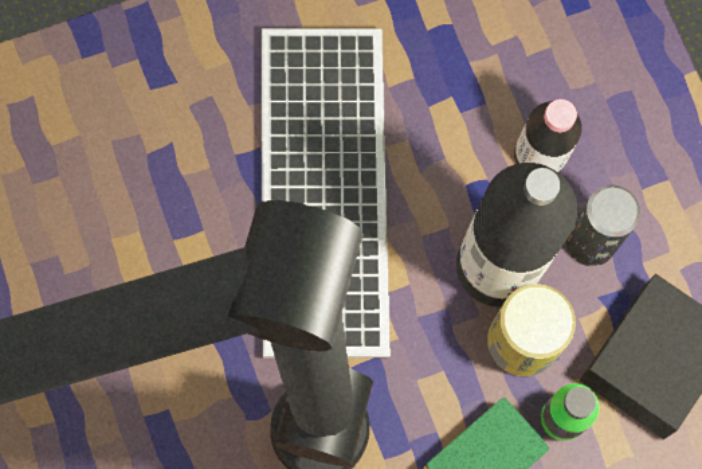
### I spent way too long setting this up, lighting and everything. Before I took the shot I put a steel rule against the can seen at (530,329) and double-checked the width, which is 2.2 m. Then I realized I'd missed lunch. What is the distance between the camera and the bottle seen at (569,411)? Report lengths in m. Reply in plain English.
That's 1.8 m.

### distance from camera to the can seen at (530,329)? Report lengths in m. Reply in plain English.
Depth: 1.82 m.

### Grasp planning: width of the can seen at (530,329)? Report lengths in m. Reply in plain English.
Roughly 0.07 m. The 2.2 m figure must have the wrong number or unit.

